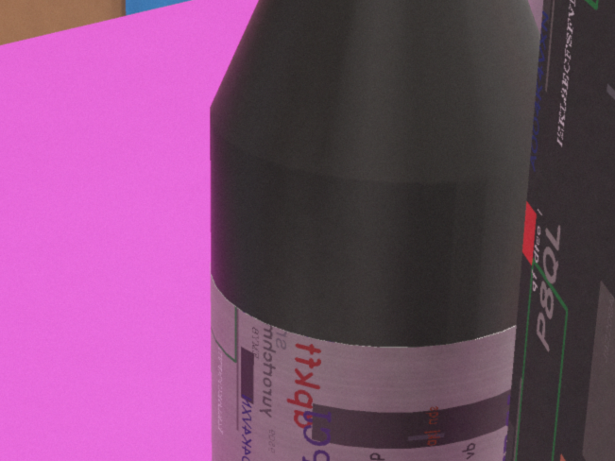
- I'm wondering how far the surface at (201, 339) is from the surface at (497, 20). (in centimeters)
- Approximately 34.9 cm
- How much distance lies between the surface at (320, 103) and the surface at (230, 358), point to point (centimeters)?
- Approximately 6.5 cm
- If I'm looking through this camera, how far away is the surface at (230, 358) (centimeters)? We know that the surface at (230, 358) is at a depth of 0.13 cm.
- That 0.13 cm doesn't fit this picture. I'd estimate 35.2 cm.
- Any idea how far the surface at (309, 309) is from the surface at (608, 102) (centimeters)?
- Approximately 15.2 cm
